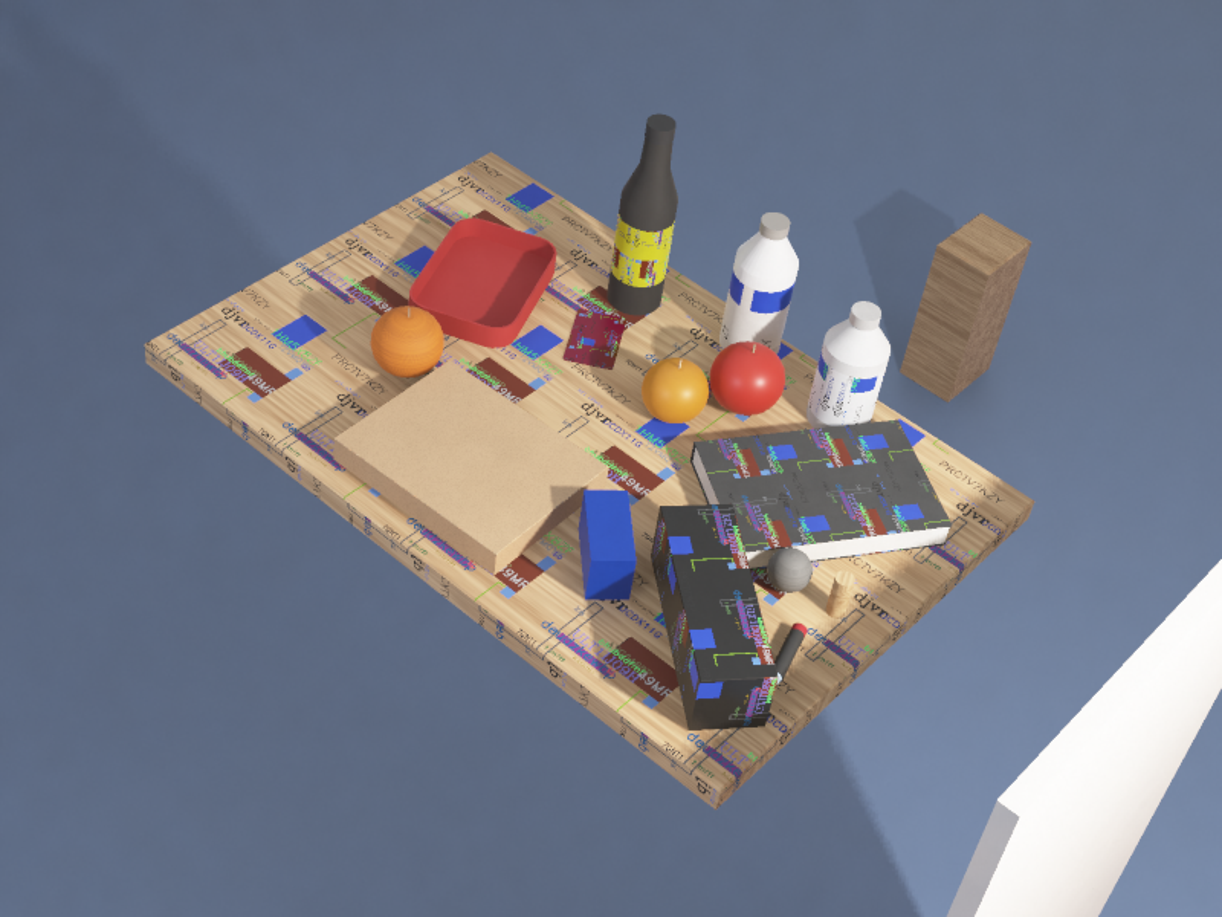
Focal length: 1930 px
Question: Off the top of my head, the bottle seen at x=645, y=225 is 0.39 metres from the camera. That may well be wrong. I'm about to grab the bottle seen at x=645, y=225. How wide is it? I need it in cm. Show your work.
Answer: Depth ≈ 200.2 cm
Edges: (618, 210), (674, 218)
Size in the image = sqrt((674 - 618)^2 + (218 - 210)^2) = 57 px
Physical size = depth * size in the image / focal length = 200.2 * 57 / 1930 = 5.9 cm
